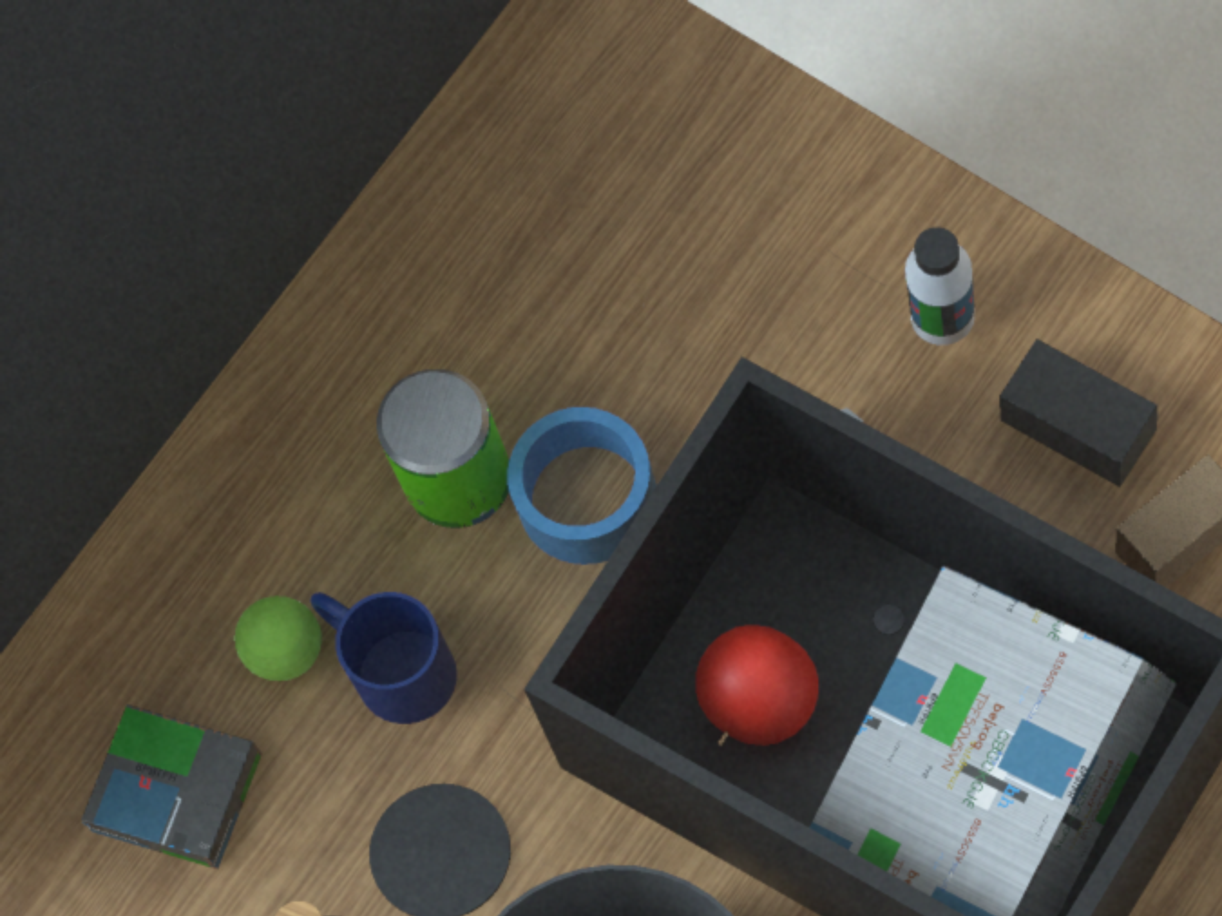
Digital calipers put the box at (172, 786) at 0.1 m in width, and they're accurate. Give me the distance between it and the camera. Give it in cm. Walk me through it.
Actual size ≈ 10.0 cm (from the question)
Edges: (103, 766), (240, 807)
Size in the image = √((240 − 103)² + (807 − 766)²) = 143 px
Focal length ≈ 3740 px
Depth = focal length × actual size ÷ size in the image = 3740 × 10.0 ÷ 143 = 261.5 cm
